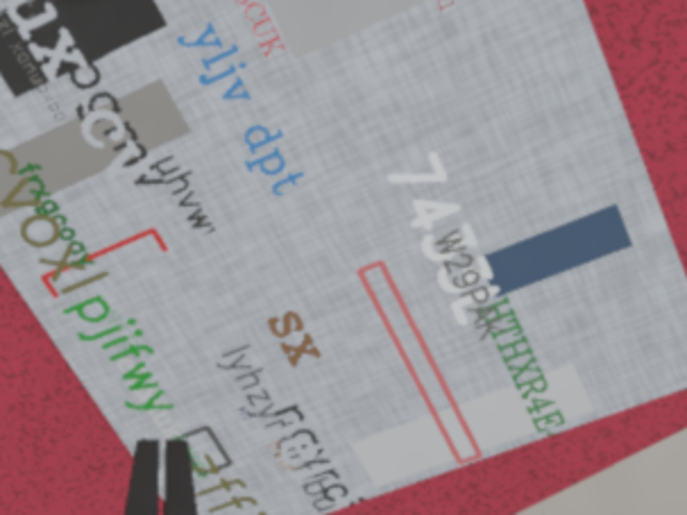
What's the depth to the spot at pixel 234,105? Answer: Around 17 inches
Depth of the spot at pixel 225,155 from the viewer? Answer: Around 17.4 inches
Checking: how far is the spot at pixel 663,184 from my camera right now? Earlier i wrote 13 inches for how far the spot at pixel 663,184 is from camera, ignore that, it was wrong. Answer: Around 18.2 inches
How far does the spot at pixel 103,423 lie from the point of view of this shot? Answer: Around 19.6 inches
